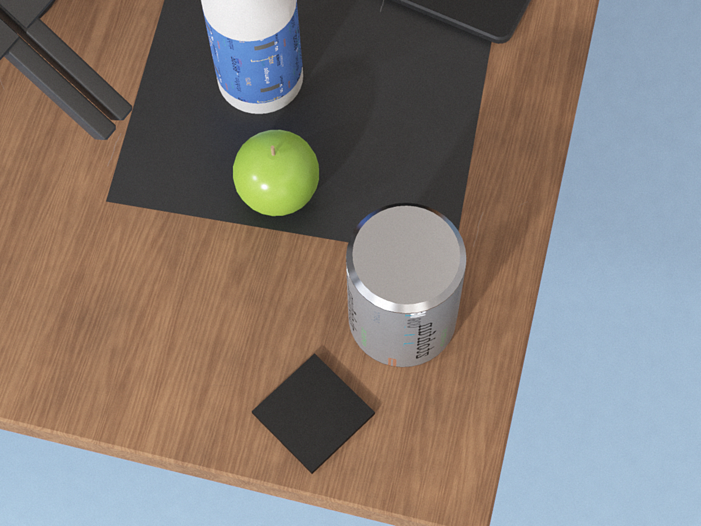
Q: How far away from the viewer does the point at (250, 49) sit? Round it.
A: In camera coordinates, the point at (250, 49) has a depth of 90 centimeters.
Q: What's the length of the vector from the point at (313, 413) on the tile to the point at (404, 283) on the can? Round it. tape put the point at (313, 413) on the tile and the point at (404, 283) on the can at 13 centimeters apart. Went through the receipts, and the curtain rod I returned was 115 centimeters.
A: Taking depth into account, the point at (313, 413) on the tile and the point at (404, 283) on the can are 13 centimeters apart.
